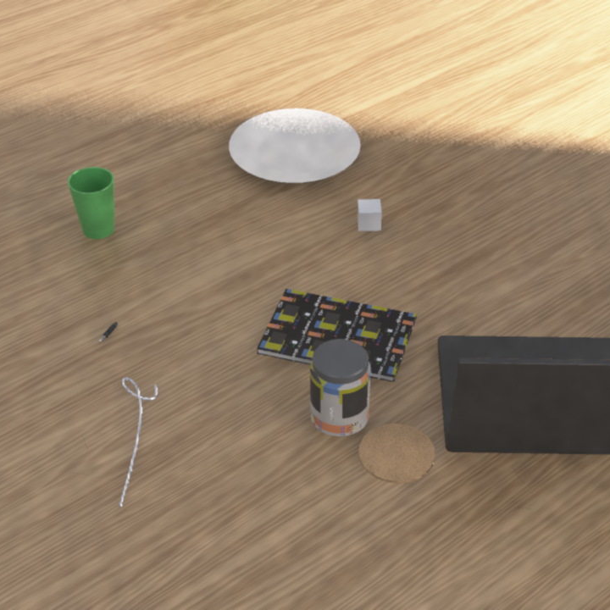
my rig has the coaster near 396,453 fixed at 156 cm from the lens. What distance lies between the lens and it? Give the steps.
Distance from the camera ≈ 156.0 cm, as given
Answer: 156.0 cm
